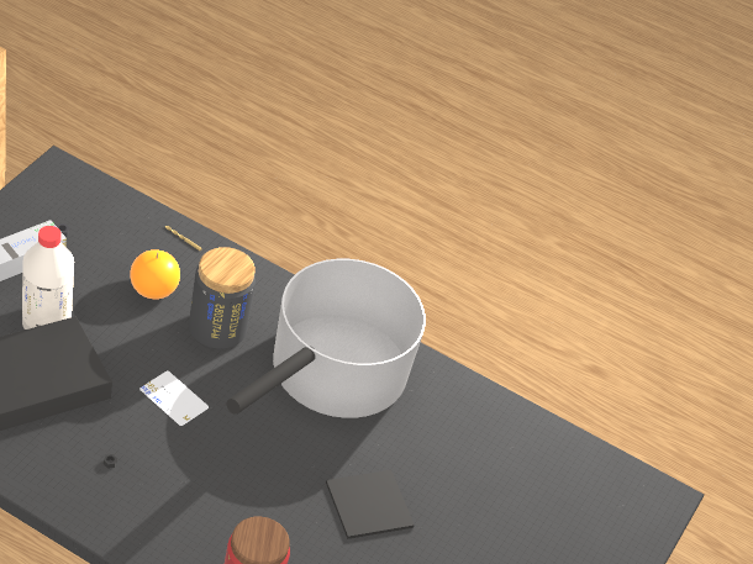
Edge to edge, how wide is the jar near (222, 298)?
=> About 8 centimetres.
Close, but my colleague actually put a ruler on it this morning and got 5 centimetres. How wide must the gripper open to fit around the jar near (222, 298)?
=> 5 centimetres
